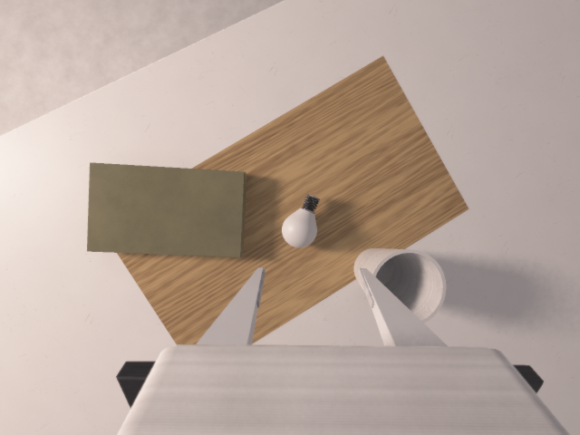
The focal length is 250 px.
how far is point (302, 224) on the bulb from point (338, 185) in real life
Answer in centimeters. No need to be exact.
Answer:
7 centimeters
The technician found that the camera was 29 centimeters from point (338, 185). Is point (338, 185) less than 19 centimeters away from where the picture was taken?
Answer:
no
